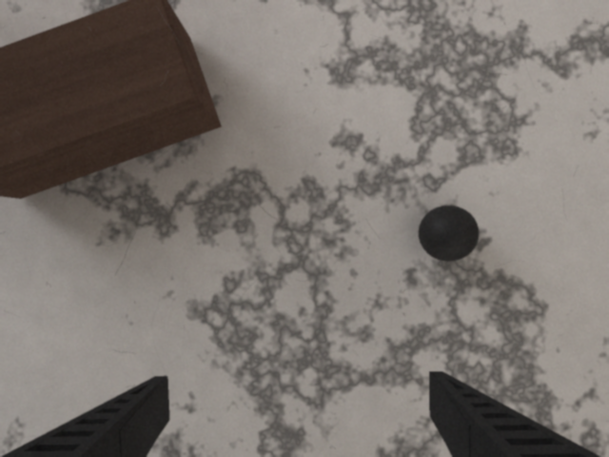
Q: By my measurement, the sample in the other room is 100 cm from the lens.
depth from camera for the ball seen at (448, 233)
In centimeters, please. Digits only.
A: 15.8
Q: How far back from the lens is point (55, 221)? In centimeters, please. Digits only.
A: 18.8
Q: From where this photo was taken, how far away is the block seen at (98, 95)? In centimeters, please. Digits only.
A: 14.8
